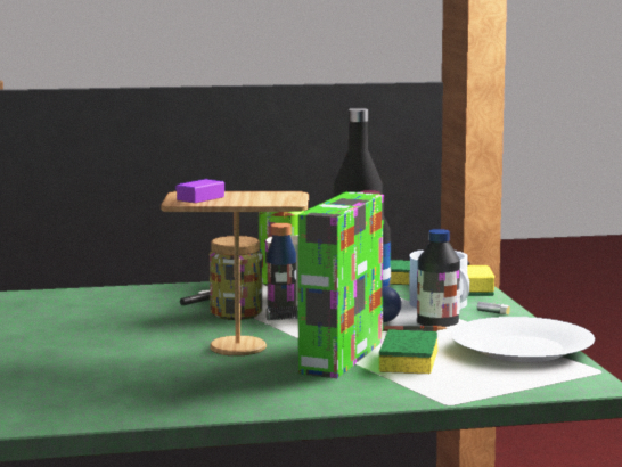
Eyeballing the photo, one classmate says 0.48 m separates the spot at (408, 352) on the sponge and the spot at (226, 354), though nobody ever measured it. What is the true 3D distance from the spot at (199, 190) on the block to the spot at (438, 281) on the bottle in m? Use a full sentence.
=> The vector from the spot at (199, 190) on the block to the spot at (438, 281) on the bottle has a length of 0.39 m.
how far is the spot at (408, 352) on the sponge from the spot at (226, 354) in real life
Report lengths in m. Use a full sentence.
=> Taking depth into account, the spot at (408, 352) on the sponge and the spot at (226, 354) are 0.26 m apart.
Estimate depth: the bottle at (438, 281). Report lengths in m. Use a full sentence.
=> Measured from the camera, the bottle at (438, 281) is 2.06 m away.
